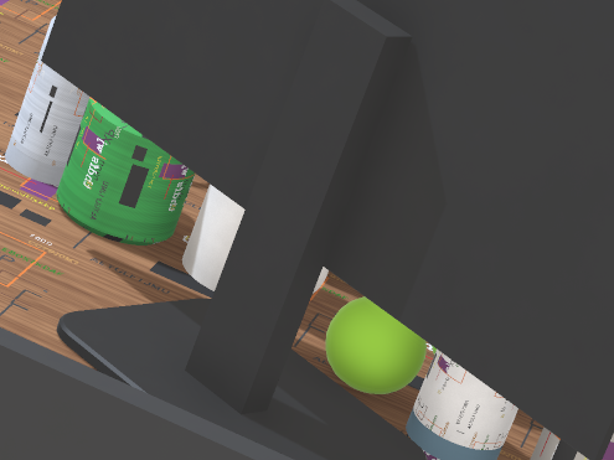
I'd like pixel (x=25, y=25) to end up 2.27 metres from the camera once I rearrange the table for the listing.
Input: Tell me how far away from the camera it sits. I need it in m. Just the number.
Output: 2.43
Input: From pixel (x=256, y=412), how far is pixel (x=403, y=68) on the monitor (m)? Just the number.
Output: 0.25
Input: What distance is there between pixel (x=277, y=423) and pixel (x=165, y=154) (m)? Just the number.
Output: 0.26
